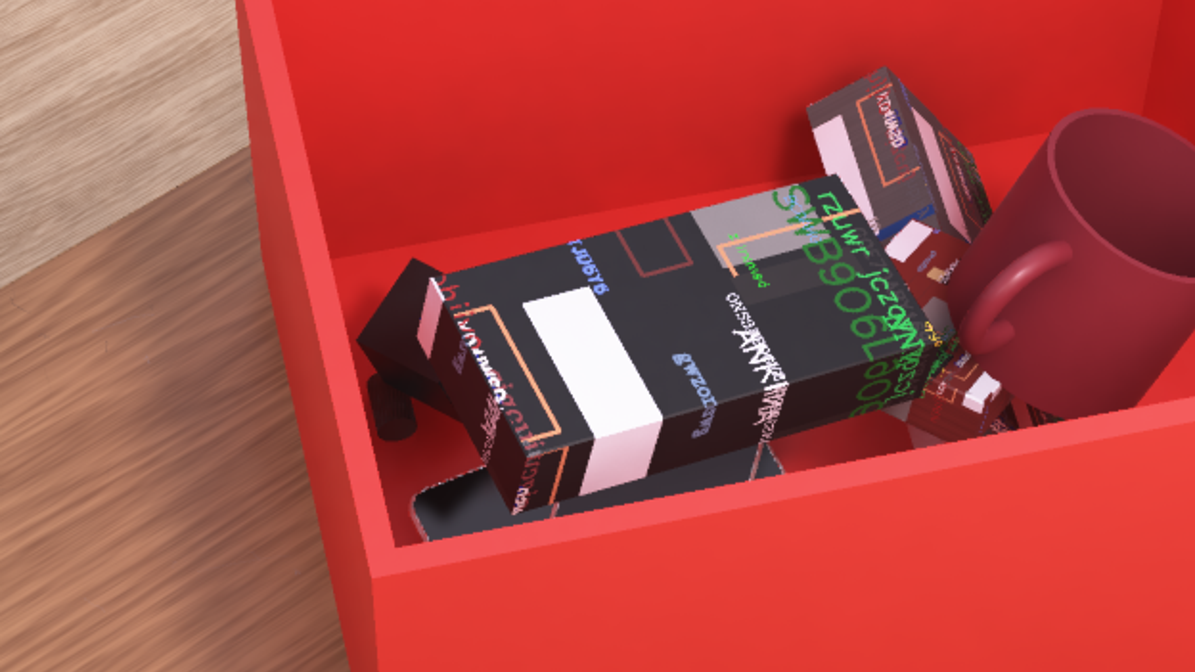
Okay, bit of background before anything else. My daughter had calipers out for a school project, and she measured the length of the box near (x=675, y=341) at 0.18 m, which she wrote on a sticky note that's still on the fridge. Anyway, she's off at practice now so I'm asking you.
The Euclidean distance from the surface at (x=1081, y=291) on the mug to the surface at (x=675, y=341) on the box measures 0.16 m.
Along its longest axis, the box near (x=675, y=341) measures 0.18 m.
